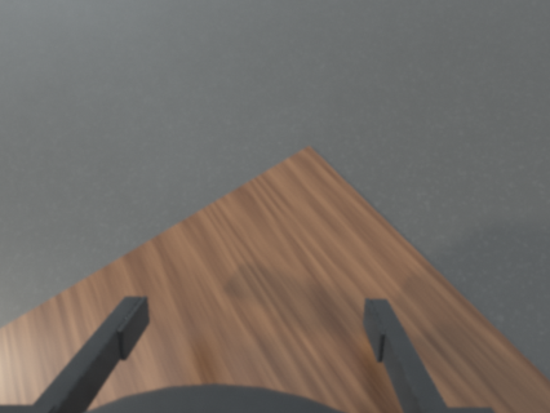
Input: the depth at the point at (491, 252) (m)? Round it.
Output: 0.19 metres
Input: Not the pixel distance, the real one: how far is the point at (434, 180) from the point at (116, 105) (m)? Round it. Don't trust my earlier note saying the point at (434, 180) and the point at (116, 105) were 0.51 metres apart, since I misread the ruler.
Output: 0.26 metres
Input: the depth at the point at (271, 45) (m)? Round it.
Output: 0.32 metres
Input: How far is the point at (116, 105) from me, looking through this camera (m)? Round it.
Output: 0.31 metres
